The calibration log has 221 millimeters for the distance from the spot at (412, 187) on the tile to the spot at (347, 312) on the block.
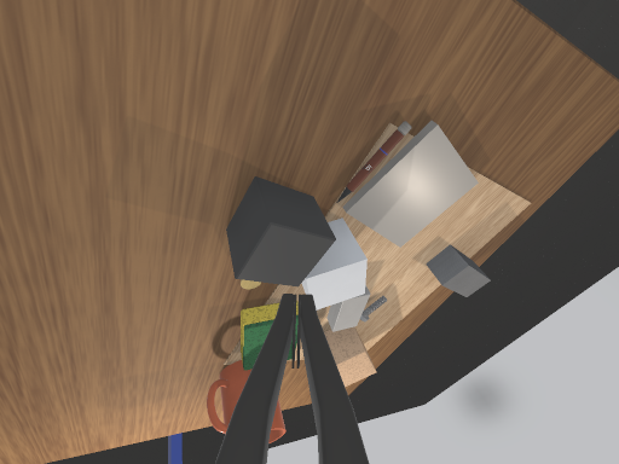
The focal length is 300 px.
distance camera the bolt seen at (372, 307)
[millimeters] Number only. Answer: 514
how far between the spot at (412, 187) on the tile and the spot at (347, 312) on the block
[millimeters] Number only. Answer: 221
